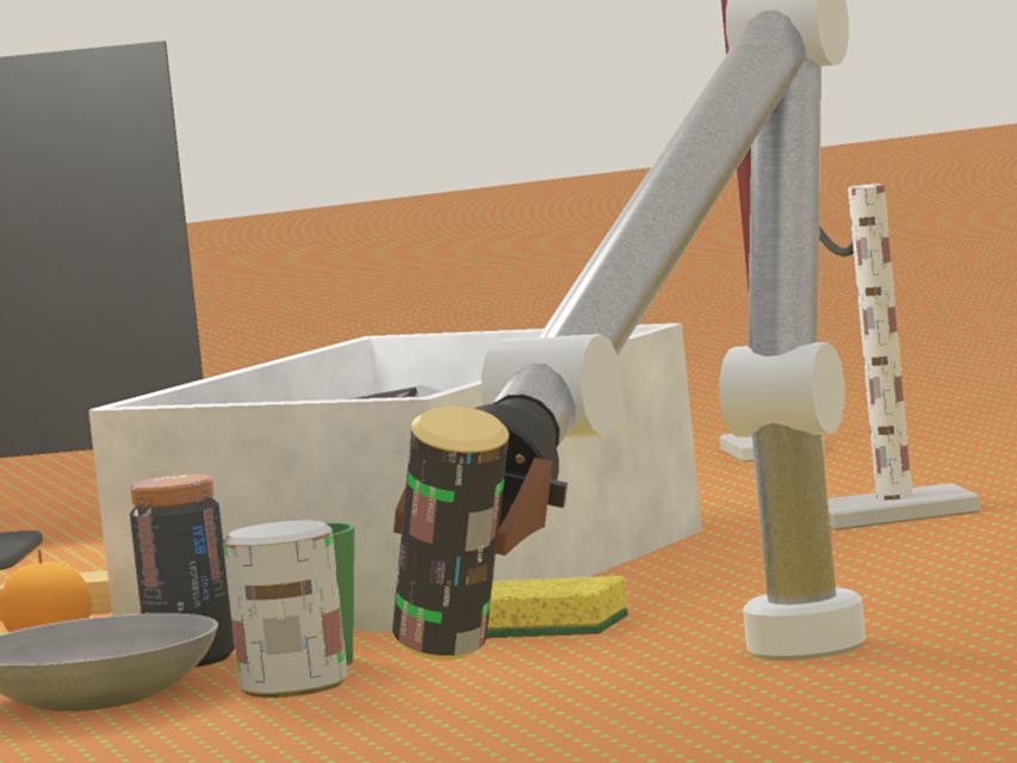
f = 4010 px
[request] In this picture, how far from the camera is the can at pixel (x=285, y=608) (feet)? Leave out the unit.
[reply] 8.8
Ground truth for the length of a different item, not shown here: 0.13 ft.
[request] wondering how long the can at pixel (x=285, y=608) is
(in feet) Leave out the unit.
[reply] 0.4
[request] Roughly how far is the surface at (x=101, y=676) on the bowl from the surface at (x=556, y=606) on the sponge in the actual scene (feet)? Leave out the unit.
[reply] 1.1
